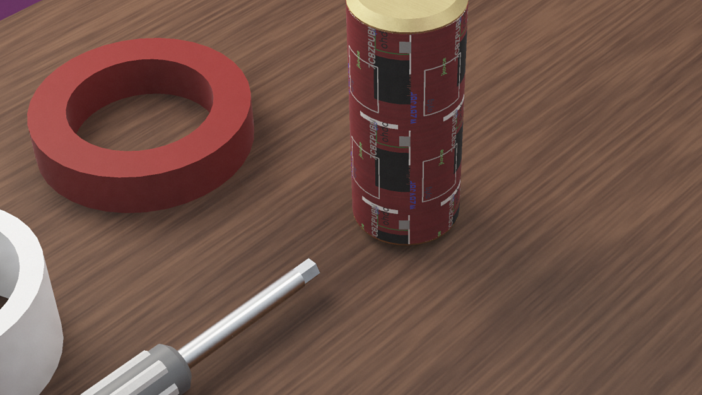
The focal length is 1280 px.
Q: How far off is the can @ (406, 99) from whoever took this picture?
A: 558 mm
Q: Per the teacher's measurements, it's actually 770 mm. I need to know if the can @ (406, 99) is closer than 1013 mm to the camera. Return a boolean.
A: true
